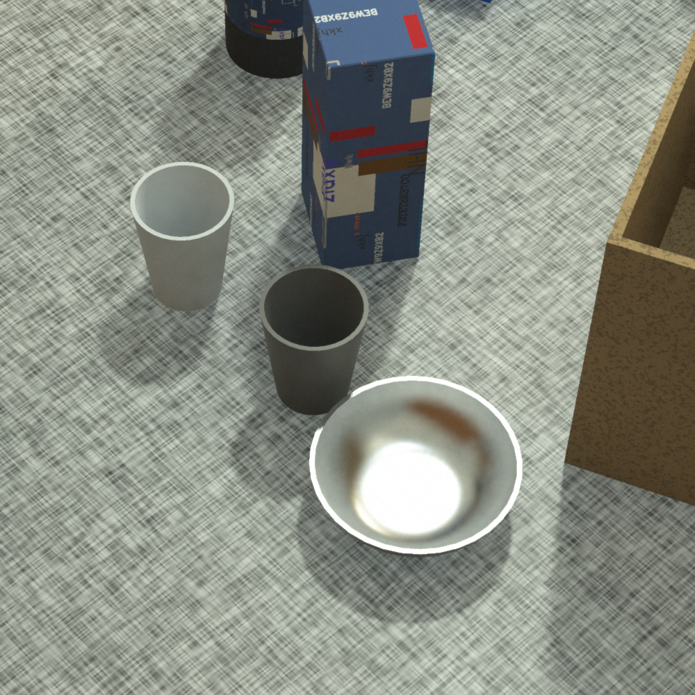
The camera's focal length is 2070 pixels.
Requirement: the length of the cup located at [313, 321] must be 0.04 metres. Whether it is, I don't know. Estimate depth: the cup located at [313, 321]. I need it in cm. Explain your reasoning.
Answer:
True span ≈ 9.7 cm
Opposite edges: (288, 407), (324, 266)
Apparent span = √((324 − 288)² + (407 − 266)²) = 146 px
Depth = focal length × true span ÷ apparent span = 2070 × 9.7 ÷ 146 = 137.5 cm
